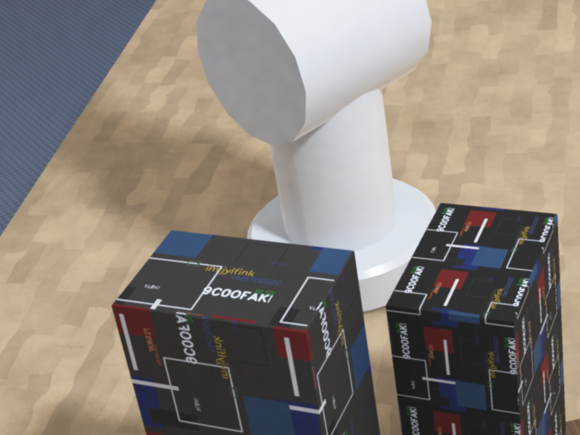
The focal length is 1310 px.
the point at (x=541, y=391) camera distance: 69.6 centimeters
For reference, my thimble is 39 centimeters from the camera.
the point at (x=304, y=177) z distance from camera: 88.4 centimeters
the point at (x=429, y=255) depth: 67.4 centimeters
